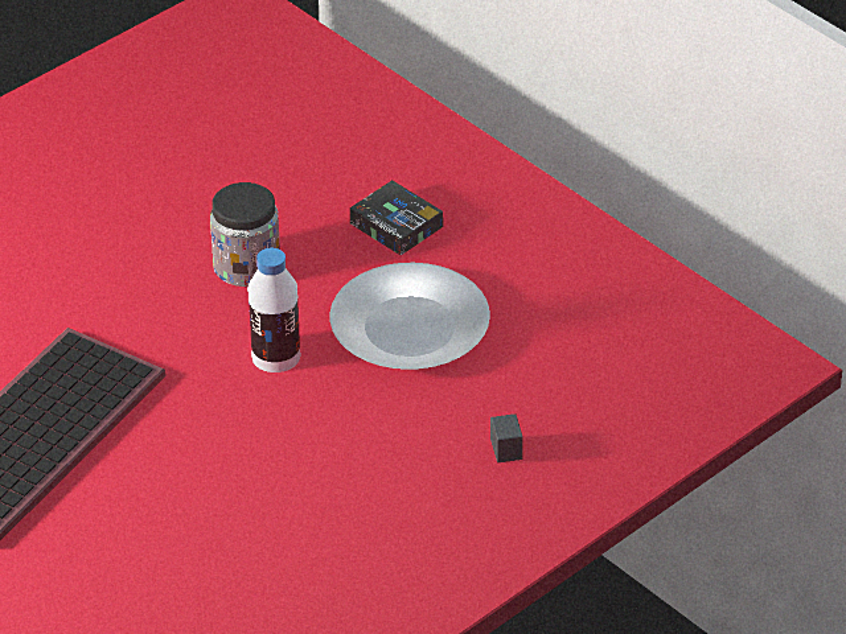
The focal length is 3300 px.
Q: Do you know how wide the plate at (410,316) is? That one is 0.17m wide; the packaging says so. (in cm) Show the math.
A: True span ≈ 17.0 cm (as stated)
So the width is 17.0 cm.
